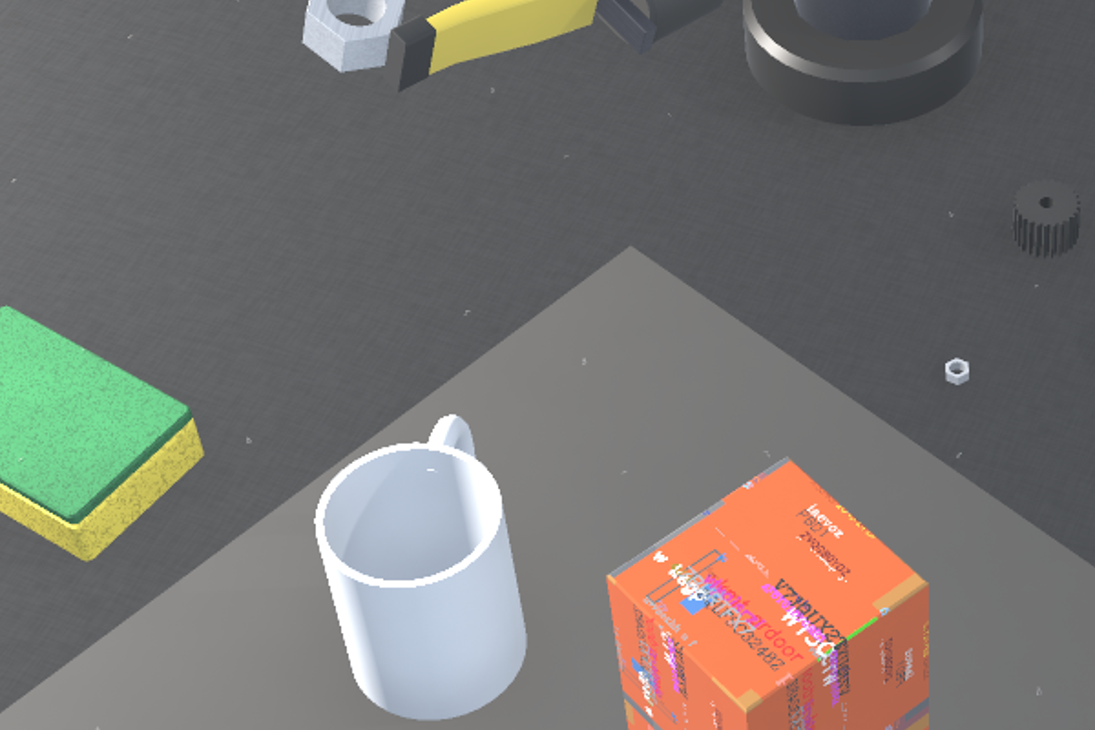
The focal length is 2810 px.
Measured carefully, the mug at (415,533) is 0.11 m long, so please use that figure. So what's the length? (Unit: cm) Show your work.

Physical size = 11.0 cm (as stated)
There's nothing to calculate: the length is 11.0 cm.
